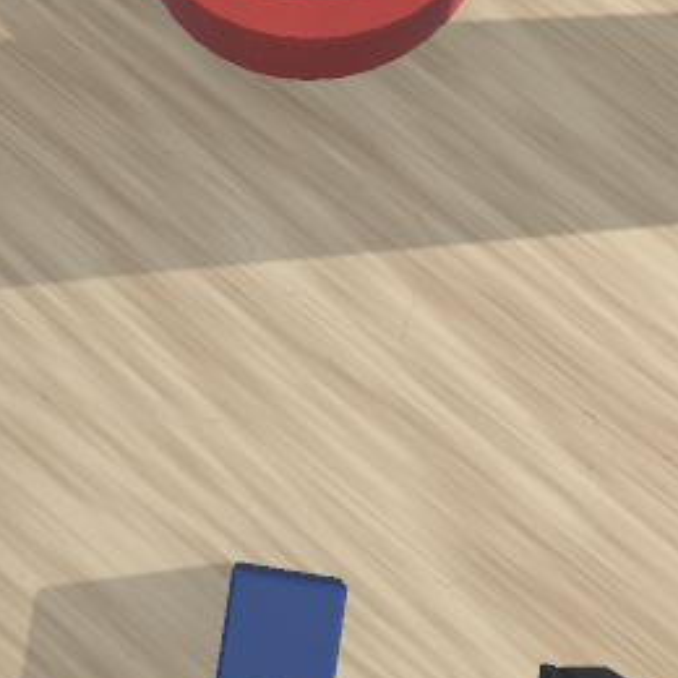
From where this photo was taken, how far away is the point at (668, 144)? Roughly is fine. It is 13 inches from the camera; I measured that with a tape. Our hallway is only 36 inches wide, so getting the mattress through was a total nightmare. 13 inches
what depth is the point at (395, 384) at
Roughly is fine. 12 inches
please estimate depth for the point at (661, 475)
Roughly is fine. 12 inches
